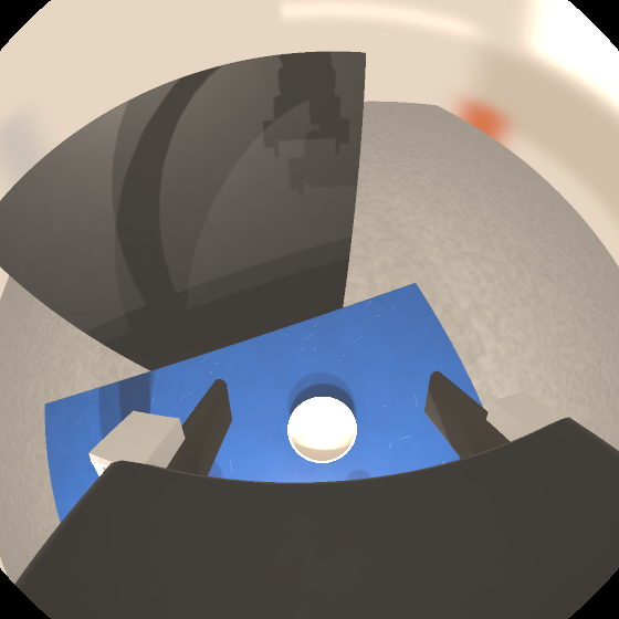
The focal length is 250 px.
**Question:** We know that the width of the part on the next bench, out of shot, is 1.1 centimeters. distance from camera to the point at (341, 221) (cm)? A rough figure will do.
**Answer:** about 72 centimeters

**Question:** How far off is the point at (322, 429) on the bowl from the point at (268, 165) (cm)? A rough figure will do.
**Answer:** about 53 centimeters

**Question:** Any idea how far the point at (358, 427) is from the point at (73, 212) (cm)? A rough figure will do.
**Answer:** about 73 centimeters

